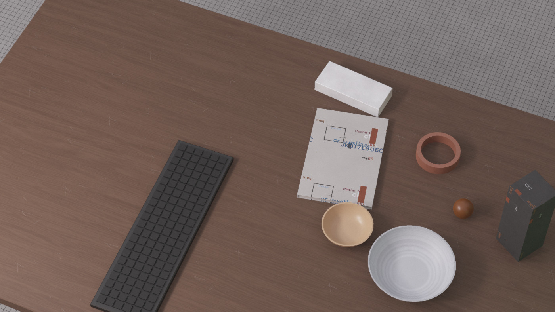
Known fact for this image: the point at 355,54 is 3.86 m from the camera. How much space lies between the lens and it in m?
Using the given value, 3.86 m.
